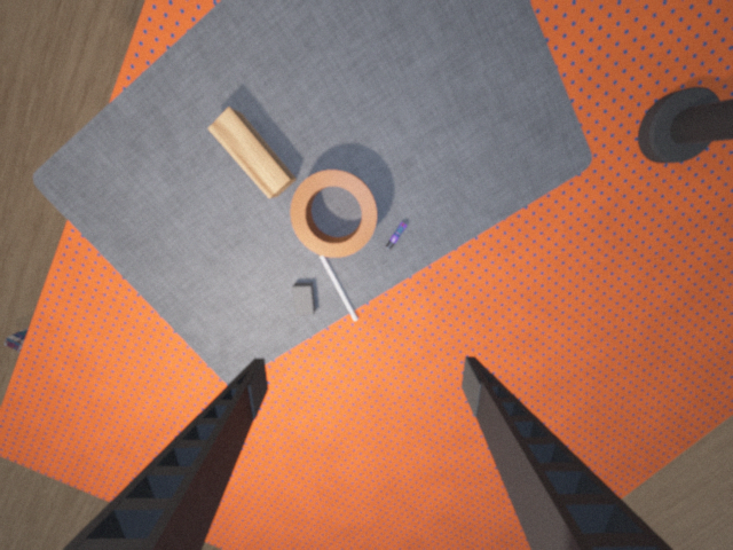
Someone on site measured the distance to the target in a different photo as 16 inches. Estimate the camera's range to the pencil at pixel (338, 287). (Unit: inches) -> Roughly 18.8 inches.
